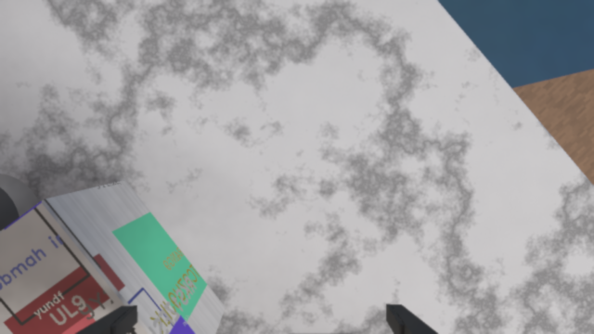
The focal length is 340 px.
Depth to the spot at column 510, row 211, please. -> ~18.5 cm
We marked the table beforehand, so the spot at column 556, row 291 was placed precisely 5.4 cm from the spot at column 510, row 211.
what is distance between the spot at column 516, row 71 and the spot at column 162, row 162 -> ~68.5 cm
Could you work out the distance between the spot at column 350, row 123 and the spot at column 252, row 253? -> ~8.7 cm
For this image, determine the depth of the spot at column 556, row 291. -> ~18.9 cm
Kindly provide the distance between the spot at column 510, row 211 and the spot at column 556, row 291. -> 5.4 cm
